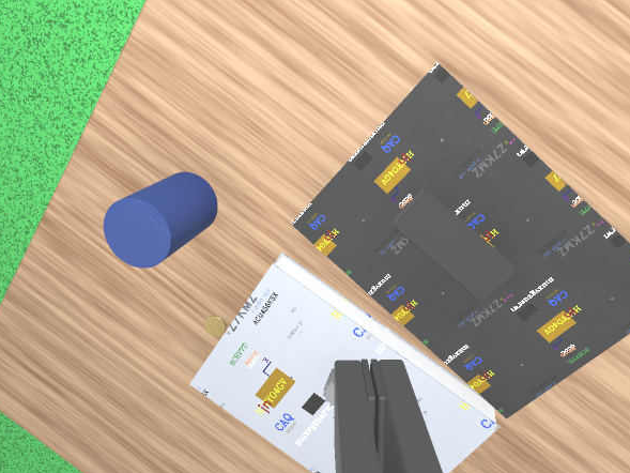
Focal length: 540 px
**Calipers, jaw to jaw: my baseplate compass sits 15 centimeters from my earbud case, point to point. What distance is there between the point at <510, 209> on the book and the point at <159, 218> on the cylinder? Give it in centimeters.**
21.4 centimeters.

